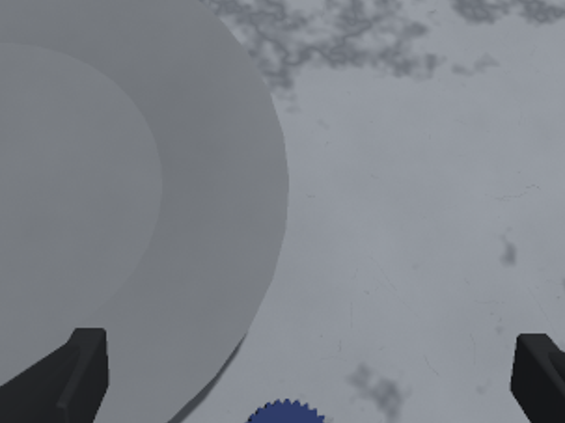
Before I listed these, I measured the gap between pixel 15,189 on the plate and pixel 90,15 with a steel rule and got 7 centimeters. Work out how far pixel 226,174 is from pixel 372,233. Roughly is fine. 5 centimeters
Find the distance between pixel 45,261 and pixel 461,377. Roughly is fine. 14 centimeters
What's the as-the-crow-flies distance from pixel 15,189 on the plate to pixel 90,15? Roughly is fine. 7 centimeters
